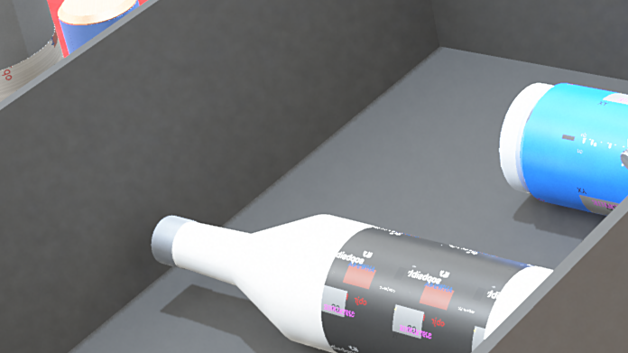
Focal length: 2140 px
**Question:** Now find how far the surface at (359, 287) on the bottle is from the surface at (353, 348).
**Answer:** 38 millimeters

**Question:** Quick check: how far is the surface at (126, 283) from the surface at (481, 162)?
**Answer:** 246 millimeters

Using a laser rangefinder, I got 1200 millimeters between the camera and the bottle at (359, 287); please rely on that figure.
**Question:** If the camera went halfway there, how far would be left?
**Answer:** 600 millimeters

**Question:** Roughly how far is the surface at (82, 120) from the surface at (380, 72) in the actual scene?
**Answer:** 295 millimeters

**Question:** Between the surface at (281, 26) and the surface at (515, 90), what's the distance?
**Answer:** 181 millimeters

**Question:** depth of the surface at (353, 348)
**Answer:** 1215 millimeters

